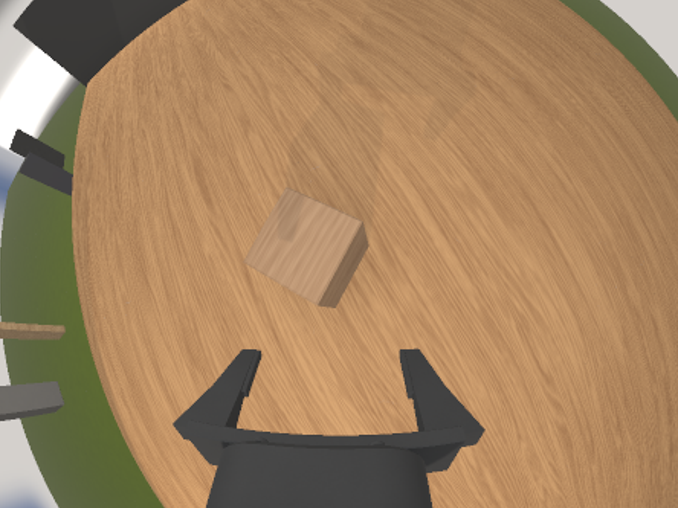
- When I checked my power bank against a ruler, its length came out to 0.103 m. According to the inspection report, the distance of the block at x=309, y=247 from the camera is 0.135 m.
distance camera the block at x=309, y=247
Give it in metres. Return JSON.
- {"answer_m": 0.135}
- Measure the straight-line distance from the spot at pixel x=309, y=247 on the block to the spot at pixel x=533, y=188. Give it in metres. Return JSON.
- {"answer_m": 0.173}
